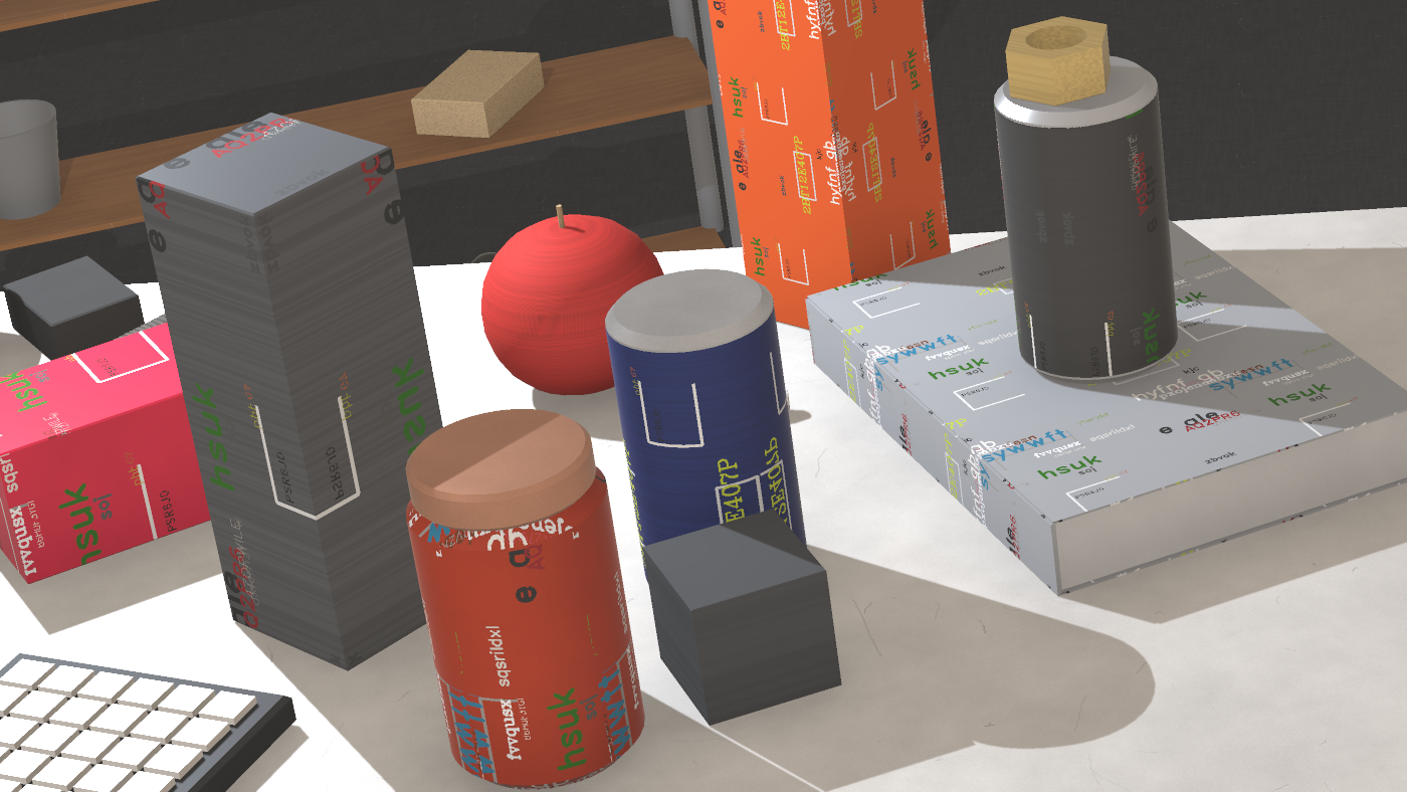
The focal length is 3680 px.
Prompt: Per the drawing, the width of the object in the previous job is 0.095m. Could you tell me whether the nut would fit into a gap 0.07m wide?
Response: yes

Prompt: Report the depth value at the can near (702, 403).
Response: about 1.41m

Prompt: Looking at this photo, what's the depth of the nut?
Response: about 1.46m

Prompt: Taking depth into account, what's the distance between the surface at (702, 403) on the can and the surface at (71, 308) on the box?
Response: about 0.44m

